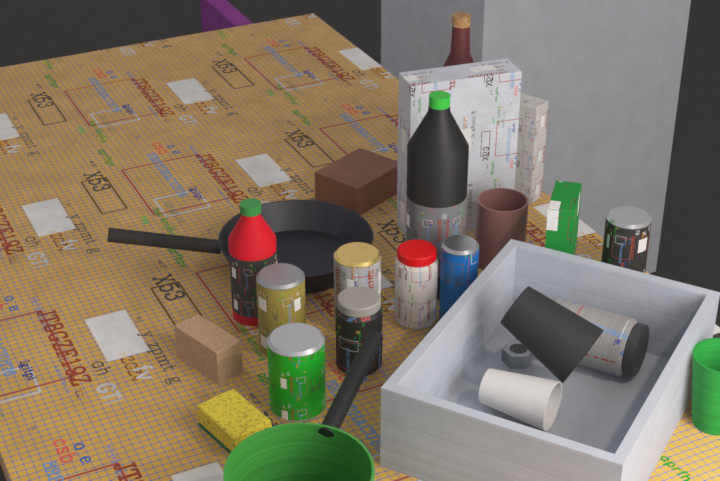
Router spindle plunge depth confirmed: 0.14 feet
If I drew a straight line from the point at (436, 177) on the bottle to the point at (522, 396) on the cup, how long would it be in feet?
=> 1.2 feet.
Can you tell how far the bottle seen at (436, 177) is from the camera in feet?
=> 6.1 feet.
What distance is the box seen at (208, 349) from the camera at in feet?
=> 5.8 feet.
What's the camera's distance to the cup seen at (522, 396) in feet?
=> 5.4 feet.
